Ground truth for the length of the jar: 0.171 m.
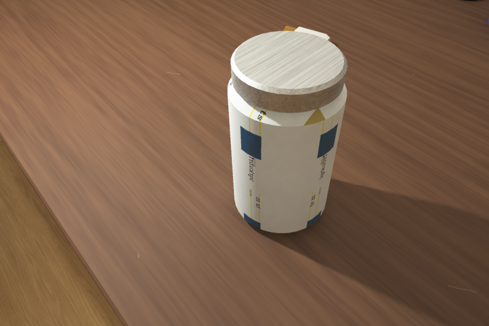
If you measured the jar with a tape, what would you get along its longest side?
0.171 m
